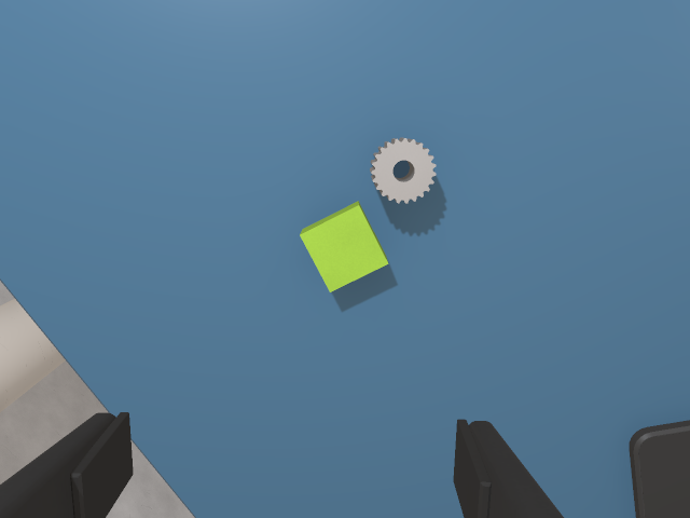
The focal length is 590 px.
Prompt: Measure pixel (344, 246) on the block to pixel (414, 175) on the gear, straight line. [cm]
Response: 4 centimetres.

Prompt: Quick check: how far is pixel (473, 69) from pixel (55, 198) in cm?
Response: 20 centimetres.

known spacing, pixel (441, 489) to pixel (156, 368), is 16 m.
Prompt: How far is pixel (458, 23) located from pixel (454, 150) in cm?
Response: 6 centimetres.

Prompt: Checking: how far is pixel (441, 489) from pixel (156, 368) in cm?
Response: I think there's been a mix-up: it looks like 16 centimetres, not 16 m.

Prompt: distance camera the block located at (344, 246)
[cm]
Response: 27 centimetres.

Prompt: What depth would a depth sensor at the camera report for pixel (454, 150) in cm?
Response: 27 centimetres.

